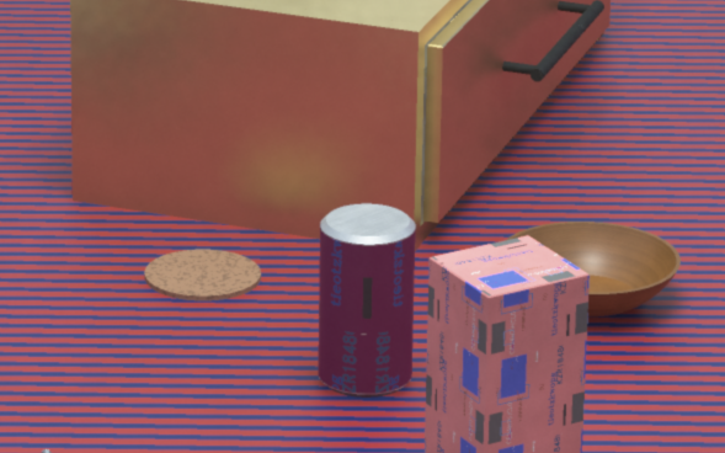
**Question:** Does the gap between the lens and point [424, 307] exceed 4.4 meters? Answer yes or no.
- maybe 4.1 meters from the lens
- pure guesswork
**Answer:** No

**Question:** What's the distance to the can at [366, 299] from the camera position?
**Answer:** 2.8 meters

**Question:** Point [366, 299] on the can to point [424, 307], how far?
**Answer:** 0.2 meters

